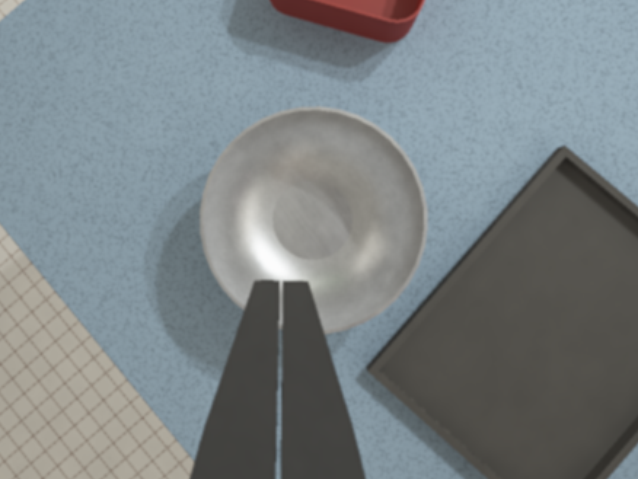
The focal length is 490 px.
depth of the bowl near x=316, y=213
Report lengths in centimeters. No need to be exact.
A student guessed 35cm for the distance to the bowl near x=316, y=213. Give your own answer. roughly 48cm
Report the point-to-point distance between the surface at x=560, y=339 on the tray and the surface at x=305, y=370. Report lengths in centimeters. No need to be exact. roughly 47cm
